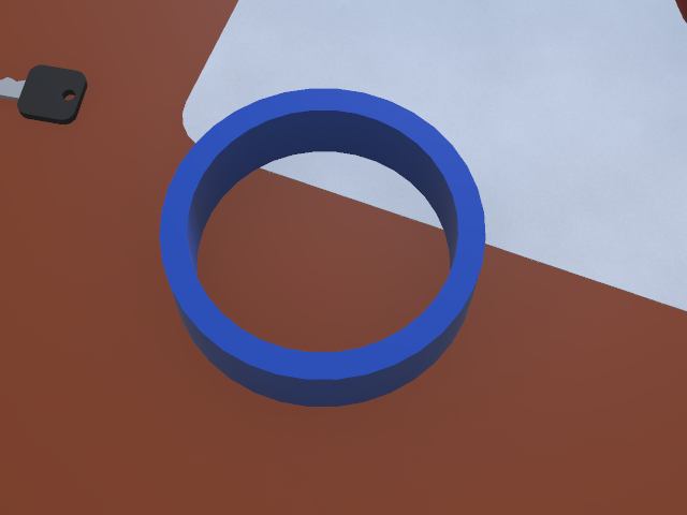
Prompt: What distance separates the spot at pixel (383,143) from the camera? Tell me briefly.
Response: 33 centimeters or so.

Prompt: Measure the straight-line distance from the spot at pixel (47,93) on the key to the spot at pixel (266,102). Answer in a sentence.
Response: I get 8 centimeters.

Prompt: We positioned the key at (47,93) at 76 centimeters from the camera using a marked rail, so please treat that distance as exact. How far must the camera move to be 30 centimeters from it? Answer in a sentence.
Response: Going by the figure you gave, it's 46 centimeters.

